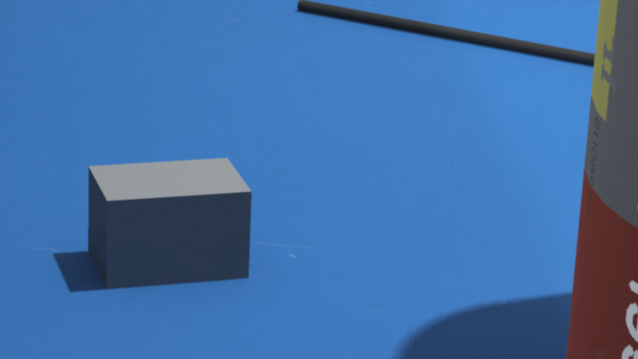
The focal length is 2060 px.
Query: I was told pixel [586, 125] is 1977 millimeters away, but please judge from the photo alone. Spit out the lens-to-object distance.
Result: It's roughly 500 millimeters from the lens.
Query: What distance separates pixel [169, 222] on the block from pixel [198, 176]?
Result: Roughly 14 millimeters in a straight line.
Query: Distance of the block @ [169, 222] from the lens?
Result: Depth: 395 millimeters.
